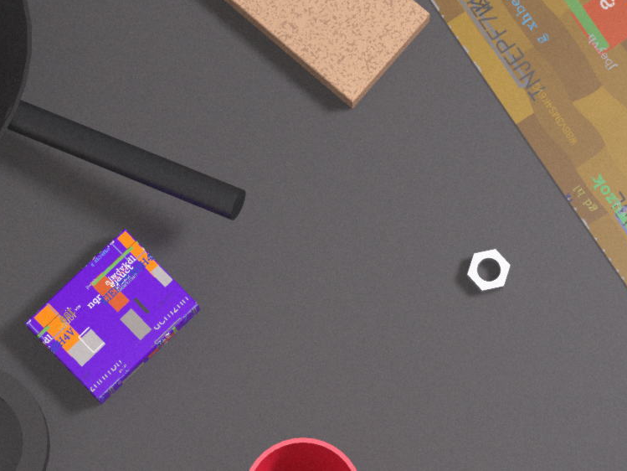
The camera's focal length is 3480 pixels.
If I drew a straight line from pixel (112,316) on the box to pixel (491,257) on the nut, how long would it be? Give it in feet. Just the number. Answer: 0.9
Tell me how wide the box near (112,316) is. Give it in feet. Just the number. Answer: 0.3
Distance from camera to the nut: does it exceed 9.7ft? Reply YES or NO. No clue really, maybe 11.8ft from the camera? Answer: NO
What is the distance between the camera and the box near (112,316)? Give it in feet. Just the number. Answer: 7.7
